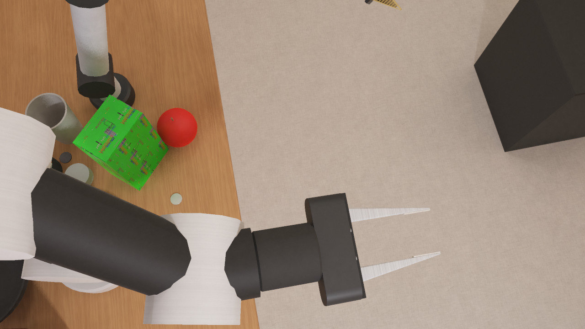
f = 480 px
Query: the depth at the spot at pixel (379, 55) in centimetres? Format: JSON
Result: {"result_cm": 199.3}
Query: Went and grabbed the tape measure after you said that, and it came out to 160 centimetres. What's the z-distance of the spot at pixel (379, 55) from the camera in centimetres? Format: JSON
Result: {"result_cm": 160}
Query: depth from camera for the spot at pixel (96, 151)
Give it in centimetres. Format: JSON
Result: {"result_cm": 56.9}
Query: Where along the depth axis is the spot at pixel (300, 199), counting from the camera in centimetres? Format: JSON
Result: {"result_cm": 144.7}
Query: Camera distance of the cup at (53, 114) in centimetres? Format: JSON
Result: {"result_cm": 69.4}
